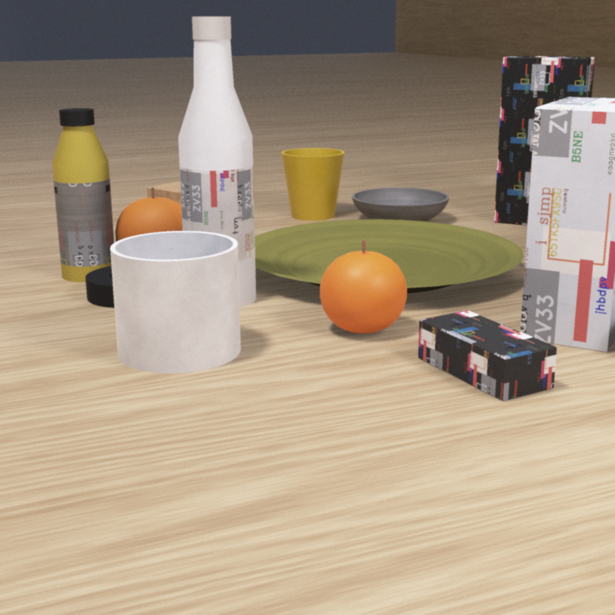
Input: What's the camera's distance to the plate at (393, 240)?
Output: Approximately 969 millimetres
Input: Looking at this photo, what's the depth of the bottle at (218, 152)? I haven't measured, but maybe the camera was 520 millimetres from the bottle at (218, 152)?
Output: Approximately 735 millimetres
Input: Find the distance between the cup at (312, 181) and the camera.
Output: Approximately 1081 millimetres
